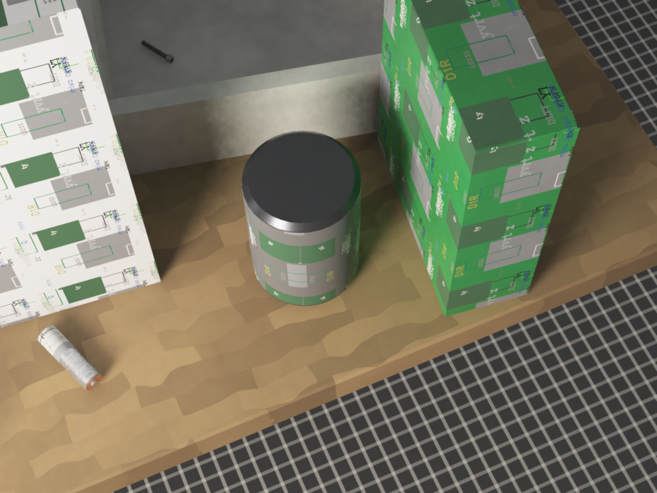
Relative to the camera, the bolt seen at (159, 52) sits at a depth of 89 centimetres.
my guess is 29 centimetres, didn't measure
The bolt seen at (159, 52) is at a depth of 89 centimetres.
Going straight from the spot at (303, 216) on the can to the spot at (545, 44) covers 31 centimetres.
